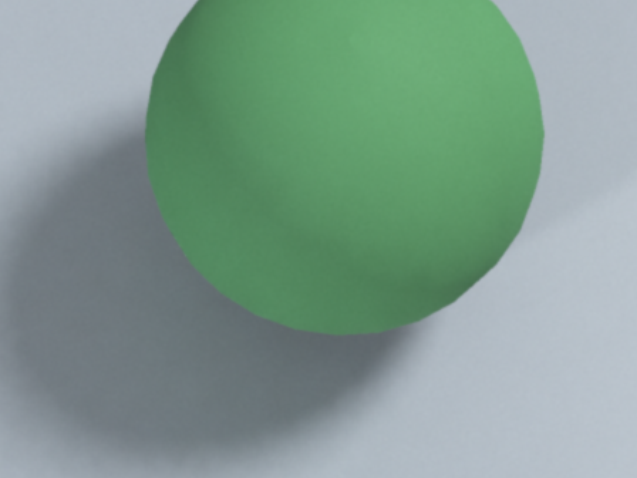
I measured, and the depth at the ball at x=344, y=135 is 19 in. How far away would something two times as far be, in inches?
38 in
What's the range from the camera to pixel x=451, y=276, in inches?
About 19.6 in
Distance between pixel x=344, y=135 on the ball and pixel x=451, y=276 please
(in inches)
About 1.1 in
